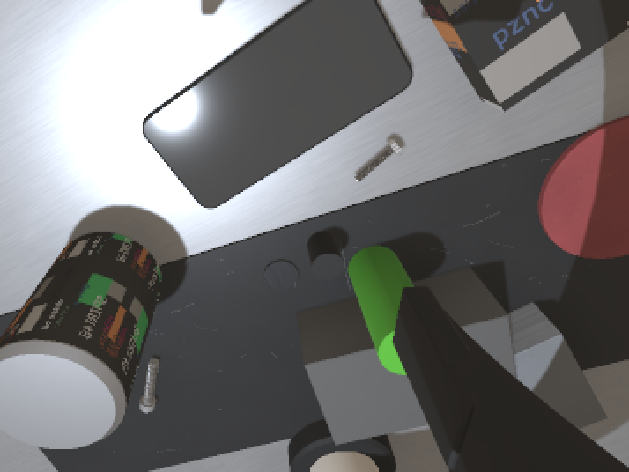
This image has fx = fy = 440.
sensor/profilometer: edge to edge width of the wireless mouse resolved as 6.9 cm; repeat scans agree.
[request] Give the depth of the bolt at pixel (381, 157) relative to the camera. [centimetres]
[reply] 28 cm
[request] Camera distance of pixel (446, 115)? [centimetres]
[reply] 28 cm
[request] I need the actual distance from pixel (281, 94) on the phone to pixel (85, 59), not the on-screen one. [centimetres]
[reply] 11.6 cm
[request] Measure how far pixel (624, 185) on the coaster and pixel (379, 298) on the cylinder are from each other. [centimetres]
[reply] 17.5 cm
